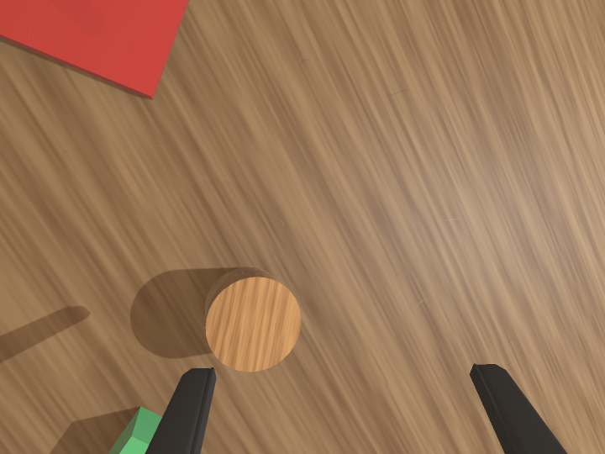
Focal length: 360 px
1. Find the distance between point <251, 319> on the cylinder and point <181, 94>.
0.1 m
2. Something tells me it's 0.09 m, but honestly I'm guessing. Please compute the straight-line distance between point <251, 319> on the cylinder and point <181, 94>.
0.1 m
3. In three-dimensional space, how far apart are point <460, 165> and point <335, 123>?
0.08 m
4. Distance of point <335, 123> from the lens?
0.18 m
